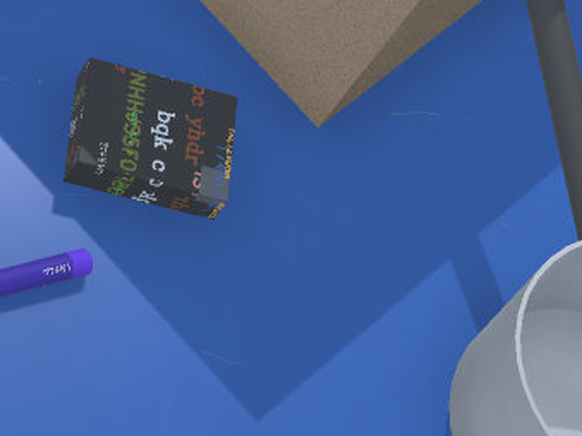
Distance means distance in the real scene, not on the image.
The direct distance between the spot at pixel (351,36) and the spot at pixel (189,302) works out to 0.2 m.
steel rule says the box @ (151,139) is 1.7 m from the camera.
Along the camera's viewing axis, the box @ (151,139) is 1.7 m out.
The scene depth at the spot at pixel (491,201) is 1.8 m.
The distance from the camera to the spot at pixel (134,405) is 1.6 m.
